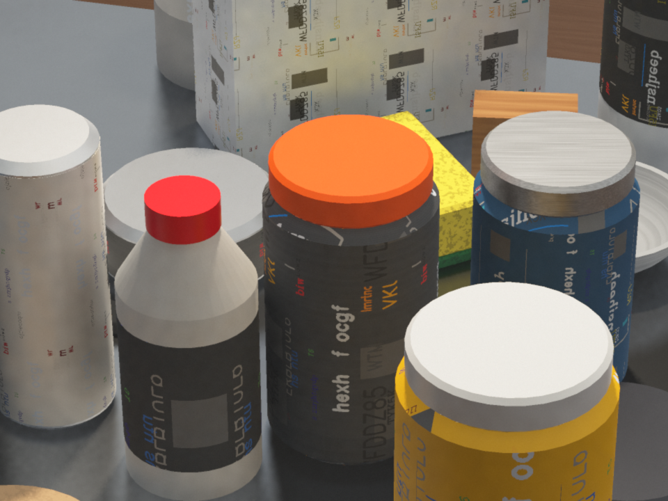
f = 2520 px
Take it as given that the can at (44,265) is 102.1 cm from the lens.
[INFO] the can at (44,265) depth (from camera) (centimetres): 102.1
